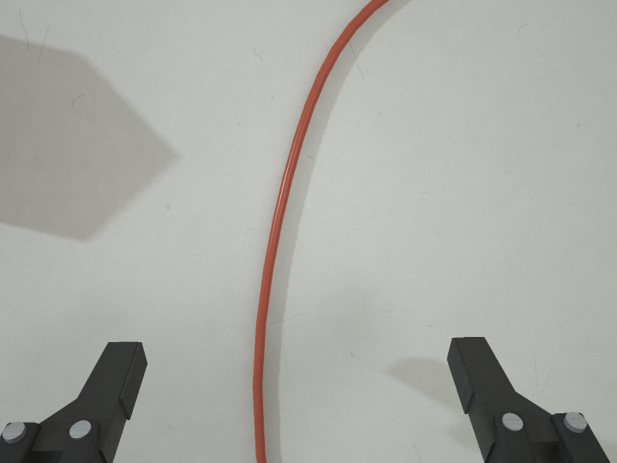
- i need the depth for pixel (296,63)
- 7.3 inches
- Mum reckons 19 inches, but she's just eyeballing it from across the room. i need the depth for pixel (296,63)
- 7.3 inches
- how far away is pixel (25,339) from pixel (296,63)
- 5.7 inches
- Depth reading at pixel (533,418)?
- 4.6 inches
